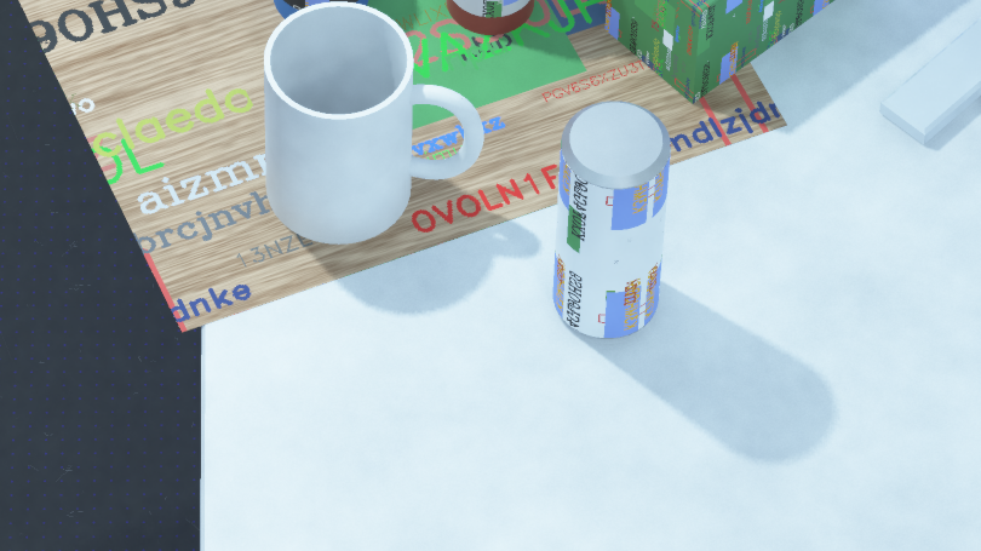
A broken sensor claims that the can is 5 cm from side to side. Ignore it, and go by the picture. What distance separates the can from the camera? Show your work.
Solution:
Real size ≈ 5.2 cm
Endpoints: (557, 215), (664, 224)
Size in pixels = sqrt((664 - 557)^2 + (224 - 215)^2) = 107 px
Focal length ≈ 5390 px
Depth = focal length * real size / size in pixels = 5390 * 5.2 / 107 = 261.9 cm
